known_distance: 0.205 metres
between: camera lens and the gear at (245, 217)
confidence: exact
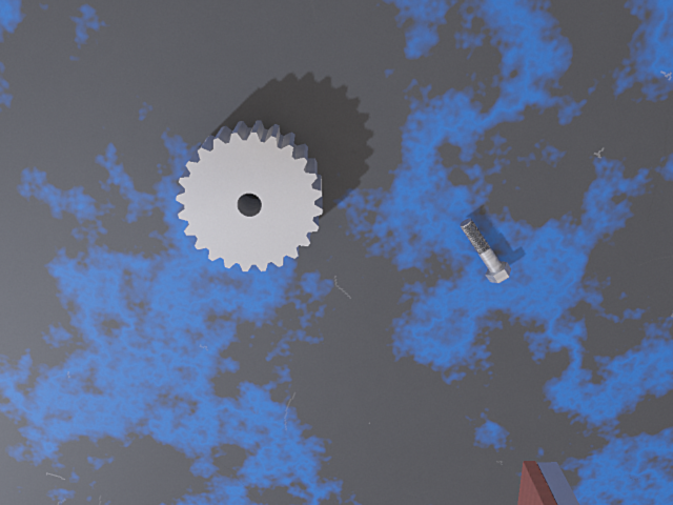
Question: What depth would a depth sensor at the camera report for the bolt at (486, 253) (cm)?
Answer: That's 22.6 cm.

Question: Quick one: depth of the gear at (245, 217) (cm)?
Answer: It's 20.5 cm, as stated.

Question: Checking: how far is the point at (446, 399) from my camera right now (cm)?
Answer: The camera is 25.5 cm from the point at (446, 399).

